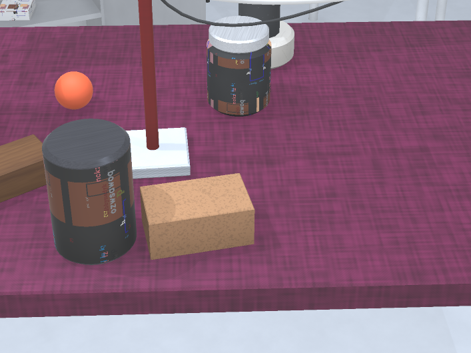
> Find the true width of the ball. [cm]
4.2 cm
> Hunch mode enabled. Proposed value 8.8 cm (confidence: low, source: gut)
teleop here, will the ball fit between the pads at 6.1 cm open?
yes
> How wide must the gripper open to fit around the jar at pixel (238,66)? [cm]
7 cm
